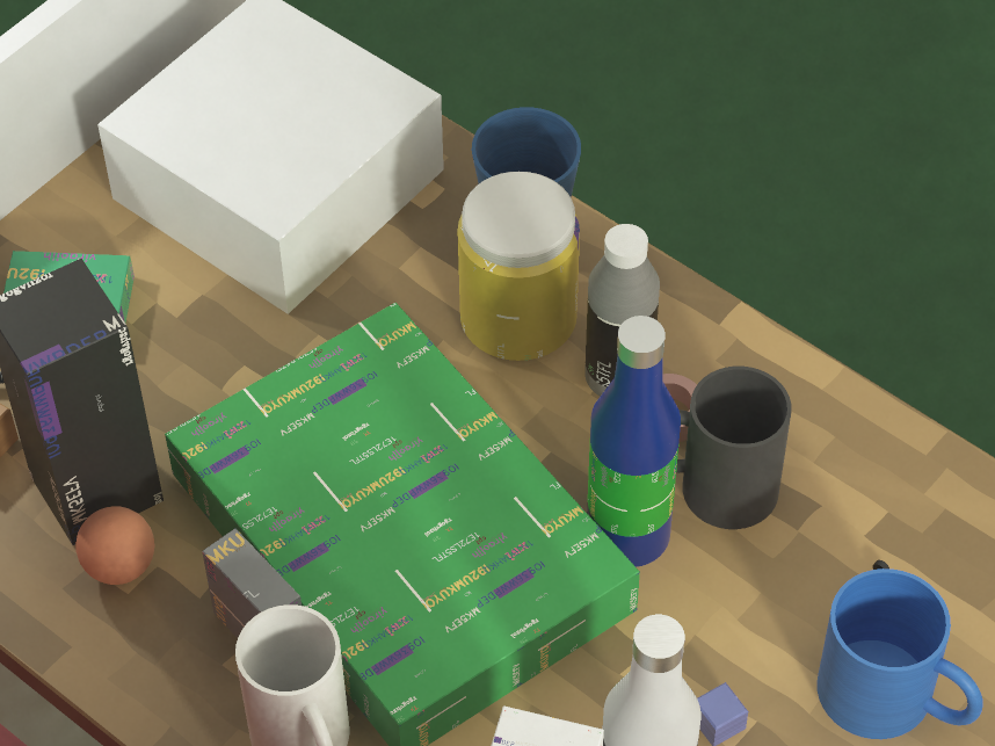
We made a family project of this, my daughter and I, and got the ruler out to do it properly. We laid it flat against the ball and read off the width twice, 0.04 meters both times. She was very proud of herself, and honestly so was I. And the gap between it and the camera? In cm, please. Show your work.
Physical size = 4.0 cm (as stated)
Opposite edges: (75, 545), (153, 545)
Size in pixels = 153 - 75 = 78 px
Focal length ≈ 2490 px
Depth = focal length * physical size / size in pixels = 2490 * 4.0 / 78 = 127.7 cm
